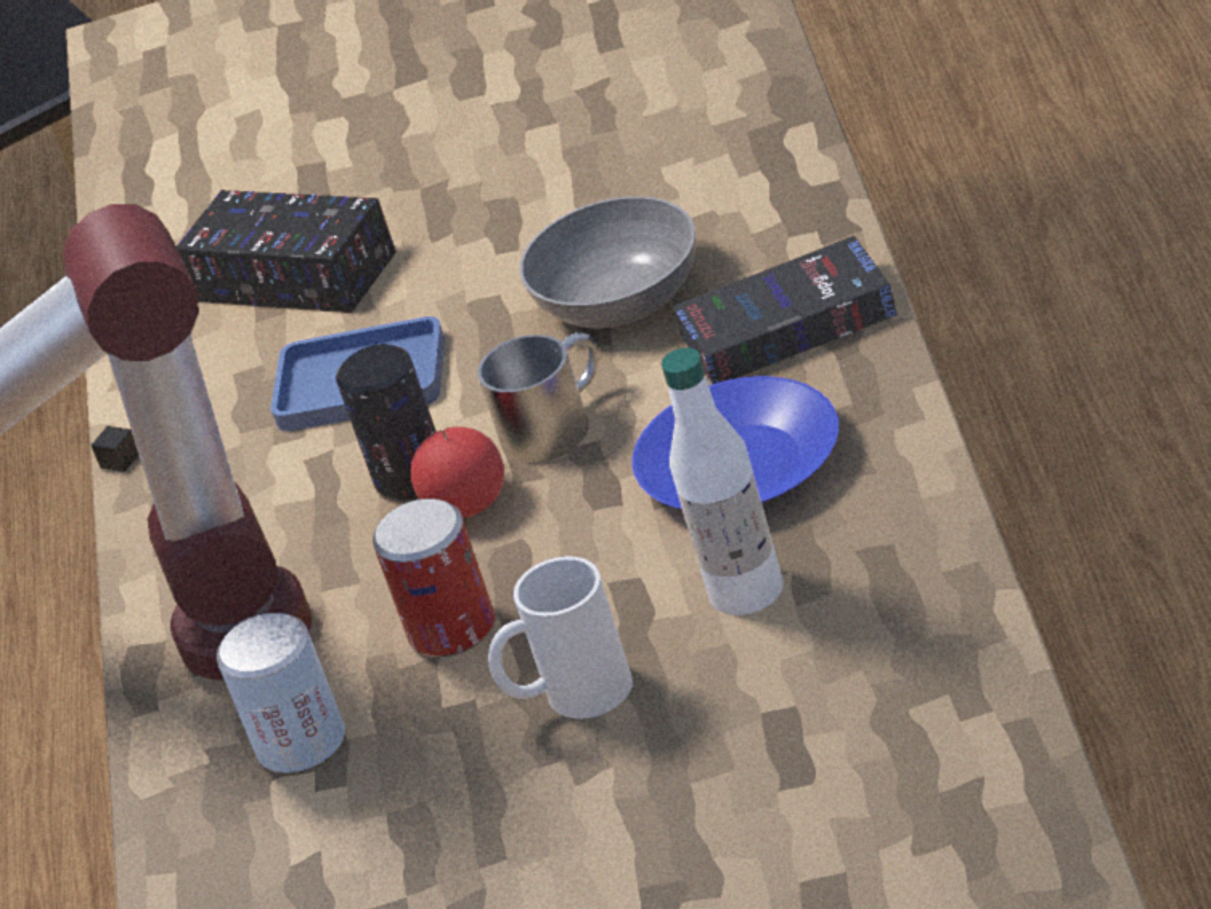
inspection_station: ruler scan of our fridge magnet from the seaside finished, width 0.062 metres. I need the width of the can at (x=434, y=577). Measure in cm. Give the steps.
Distance ≈ 284.6 cm
Opposite edges: (391, 593), (477, 563)
Span in pixels = √((477 − 391)² + (593 − 563)²) = 91 px
Focal length ≈ 3600 px
Actual span = distance × span in pixels / focal length = 284.6 × 91 / 3600 = 7.2 cm
